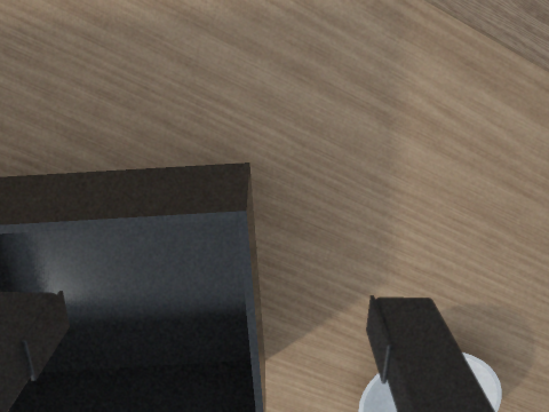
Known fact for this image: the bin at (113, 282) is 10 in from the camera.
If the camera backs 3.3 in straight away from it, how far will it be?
Going by the figure you gave, it's 13.3 in.
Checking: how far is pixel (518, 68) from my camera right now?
That's 8.4 in.
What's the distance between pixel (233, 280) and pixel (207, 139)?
3.2 in
